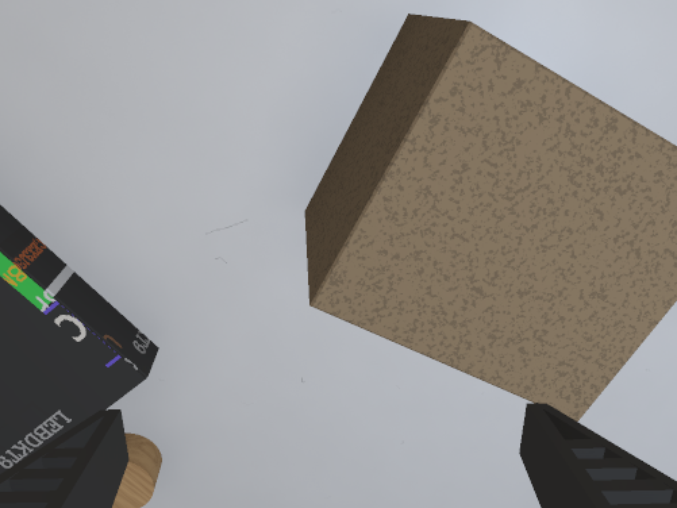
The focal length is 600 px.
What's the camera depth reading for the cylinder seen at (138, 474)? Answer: Approx. 12.1 in.
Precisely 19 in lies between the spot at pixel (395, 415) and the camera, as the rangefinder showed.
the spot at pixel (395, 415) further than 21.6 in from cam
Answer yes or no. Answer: No.
